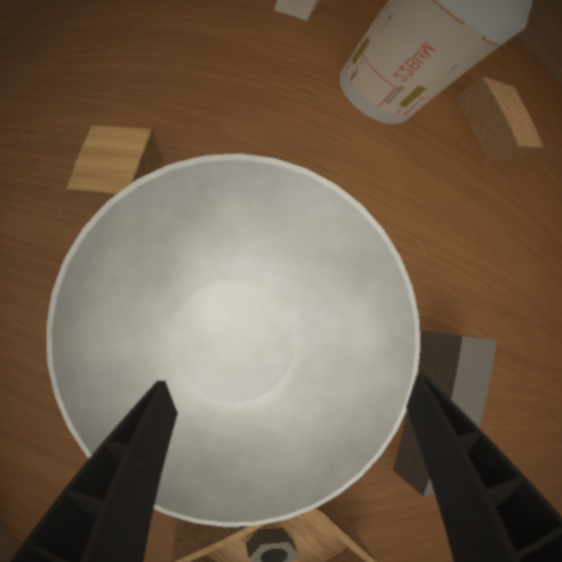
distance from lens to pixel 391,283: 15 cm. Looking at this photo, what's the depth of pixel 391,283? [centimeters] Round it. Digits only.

15

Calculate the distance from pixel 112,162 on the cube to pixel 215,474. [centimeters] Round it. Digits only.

19

